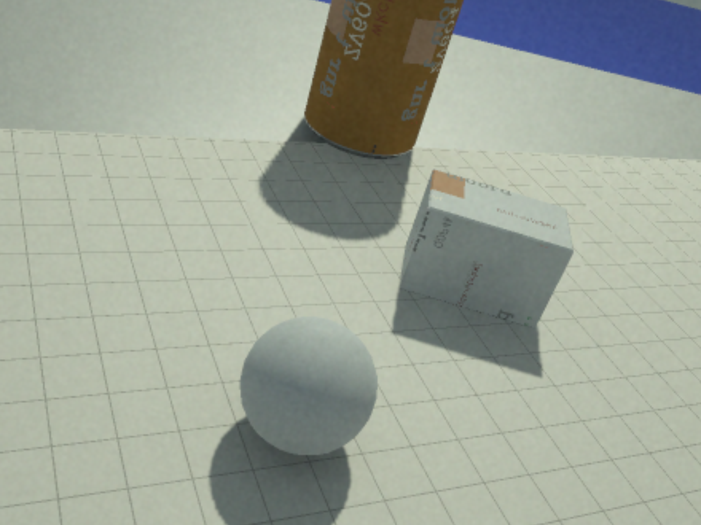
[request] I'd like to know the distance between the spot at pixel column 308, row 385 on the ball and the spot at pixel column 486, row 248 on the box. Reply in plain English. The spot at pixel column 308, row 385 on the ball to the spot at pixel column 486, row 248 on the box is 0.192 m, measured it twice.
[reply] It comes to 0.192 m.
